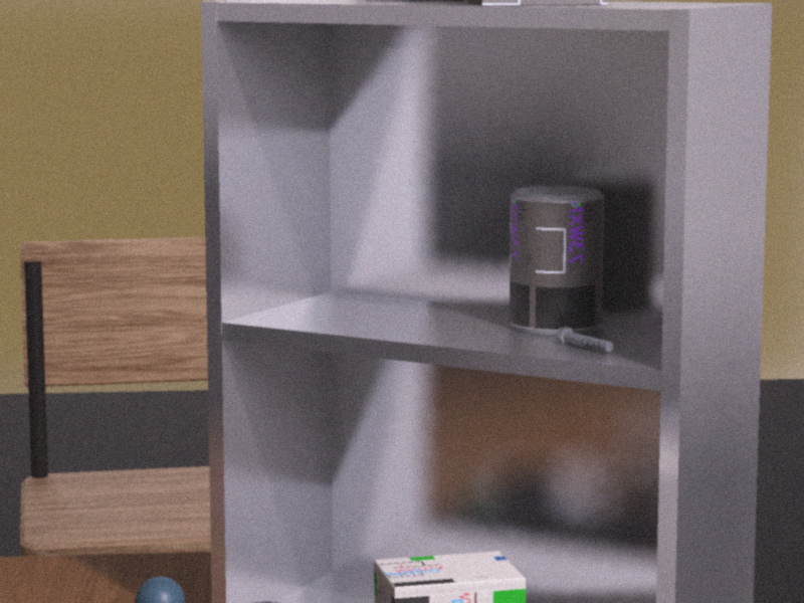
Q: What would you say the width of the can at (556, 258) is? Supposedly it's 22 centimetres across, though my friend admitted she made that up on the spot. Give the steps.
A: Distance ≈ 158.0 cm
Opposite edges: (510, 260), (602, 260)
Apparent size = 602 − 510 = 92 px
Focal length ≈ 2000 px
Physical size = distance × apparent size / focal length = 158.0 × 92 / 2000 = 7.3 cm
